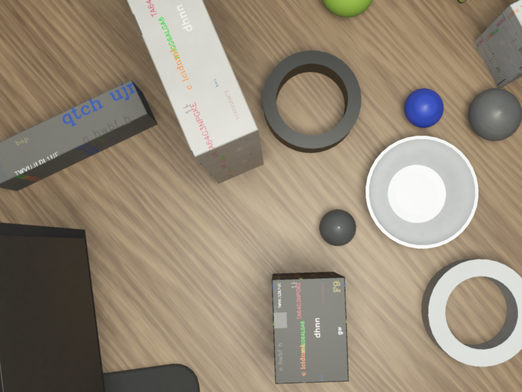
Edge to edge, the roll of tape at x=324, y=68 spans 10 cm.
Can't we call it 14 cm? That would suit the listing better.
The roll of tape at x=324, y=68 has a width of 10 cm.
